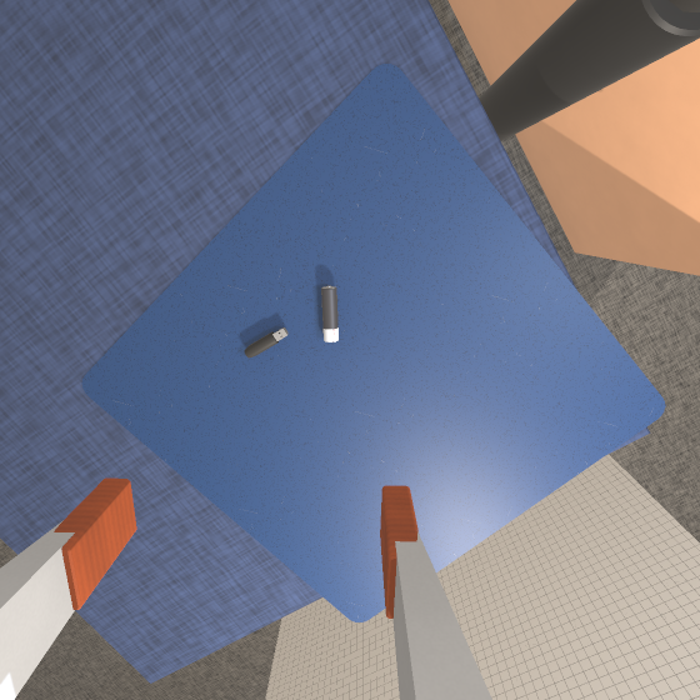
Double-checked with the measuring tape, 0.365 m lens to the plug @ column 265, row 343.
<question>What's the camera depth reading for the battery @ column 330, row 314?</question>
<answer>It's 0.354 m away.</answer>
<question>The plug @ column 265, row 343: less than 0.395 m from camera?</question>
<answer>yes</answer>
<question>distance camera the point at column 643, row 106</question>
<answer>The camera is 0.497 m from the point at column 643, row 106.</answer>
